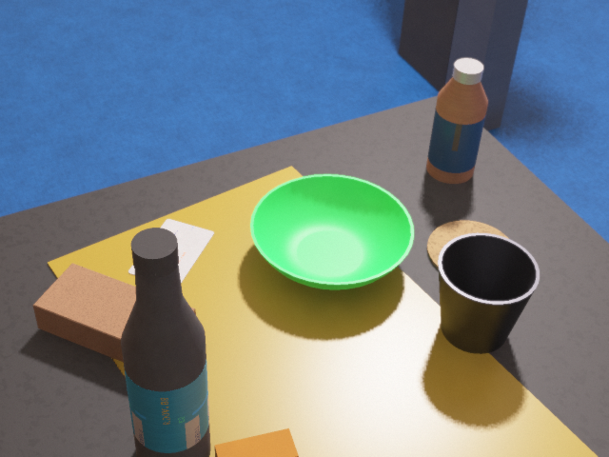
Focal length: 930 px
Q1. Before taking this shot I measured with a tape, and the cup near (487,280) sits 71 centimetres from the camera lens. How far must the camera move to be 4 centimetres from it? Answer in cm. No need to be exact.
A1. 67

